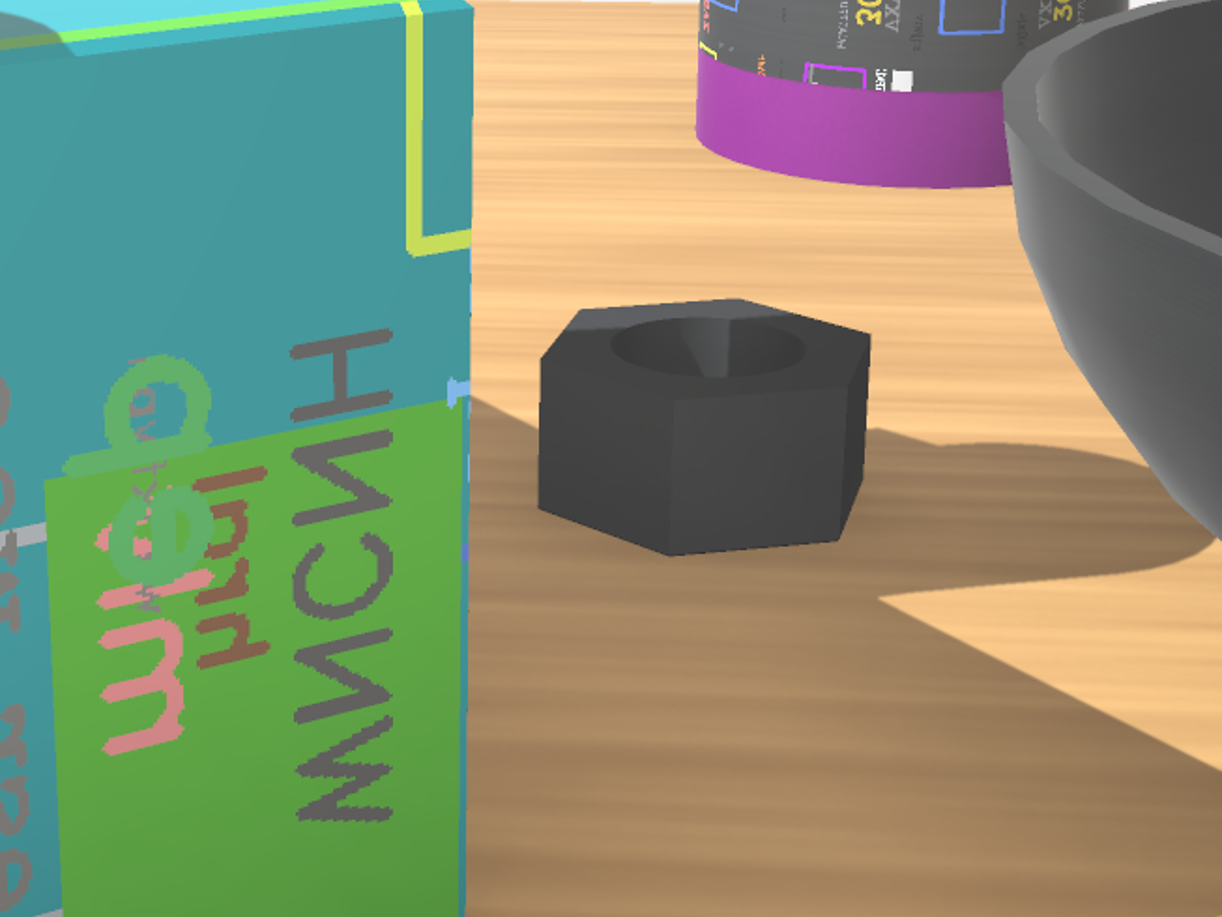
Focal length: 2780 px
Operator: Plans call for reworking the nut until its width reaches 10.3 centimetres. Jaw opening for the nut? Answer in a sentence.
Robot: I'd say 3.4 centimetres.
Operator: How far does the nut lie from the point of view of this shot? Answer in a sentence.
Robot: It's about 28.1 centimetres away.
